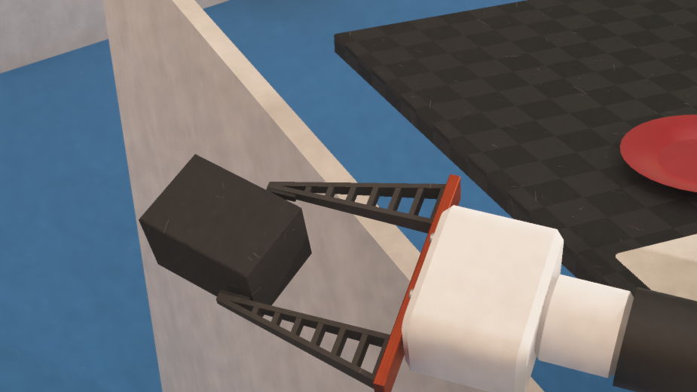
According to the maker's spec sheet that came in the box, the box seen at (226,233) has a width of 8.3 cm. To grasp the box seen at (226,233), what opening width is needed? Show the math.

Real size = 8.3 cm (as stated)
No estimate is needed, so the answer is 8.3 cm.
